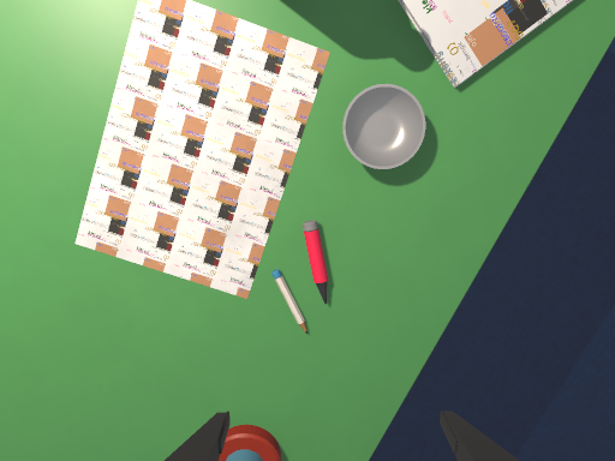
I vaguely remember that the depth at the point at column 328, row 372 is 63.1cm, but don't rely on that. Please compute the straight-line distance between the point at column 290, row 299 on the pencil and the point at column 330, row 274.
Roughly 5.7cm.
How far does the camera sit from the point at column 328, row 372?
That's 50.2cm.
